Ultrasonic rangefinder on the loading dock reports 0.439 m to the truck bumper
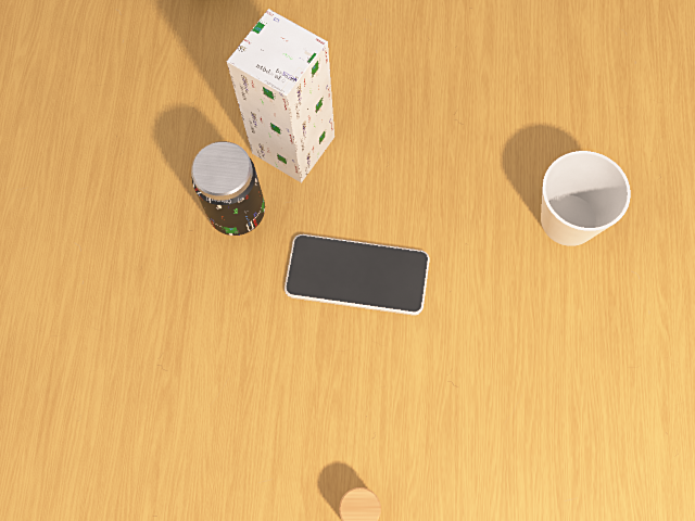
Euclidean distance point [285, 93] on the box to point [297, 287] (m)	0.229
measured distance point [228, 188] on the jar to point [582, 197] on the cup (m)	0.395
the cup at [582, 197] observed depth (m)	0.975
